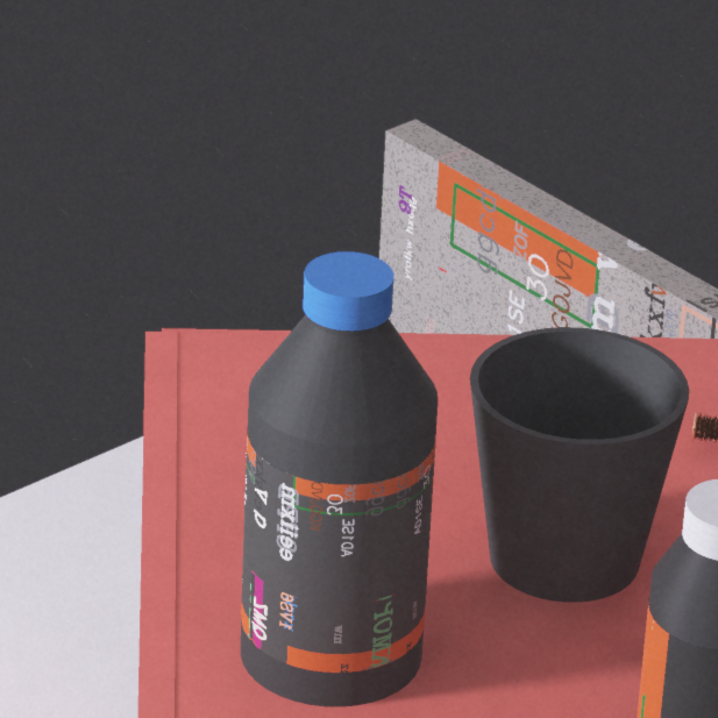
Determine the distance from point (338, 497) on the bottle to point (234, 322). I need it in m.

2.05 m

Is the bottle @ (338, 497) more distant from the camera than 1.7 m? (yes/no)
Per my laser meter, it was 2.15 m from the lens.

Yes

